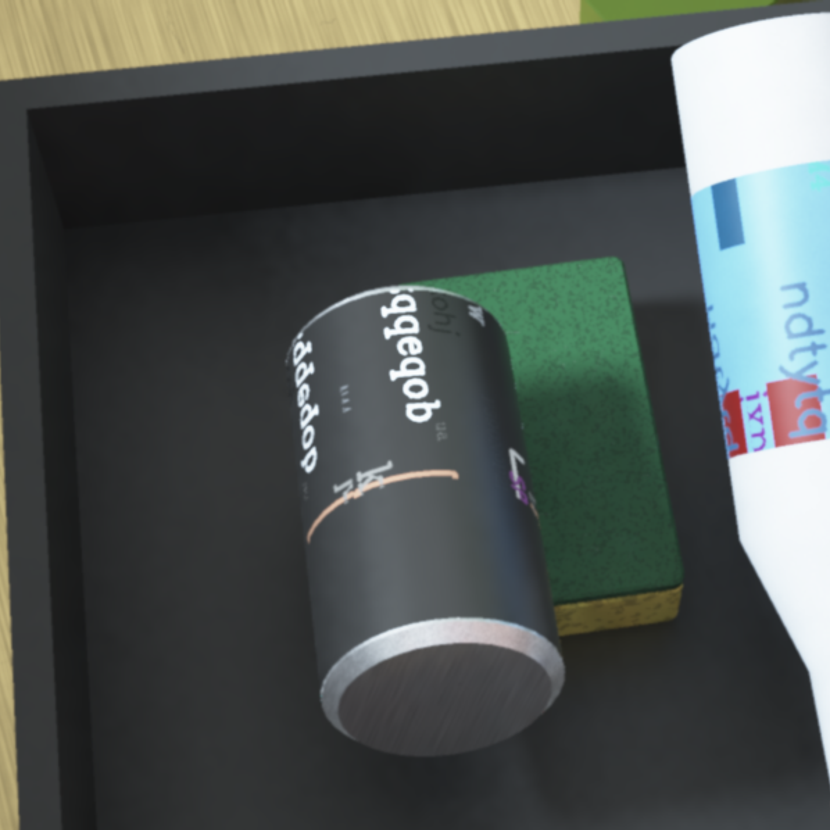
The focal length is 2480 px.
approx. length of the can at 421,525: 0.133 m.
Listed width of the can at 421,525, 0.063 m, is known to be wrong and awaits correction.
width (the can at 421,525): 0.064 m.
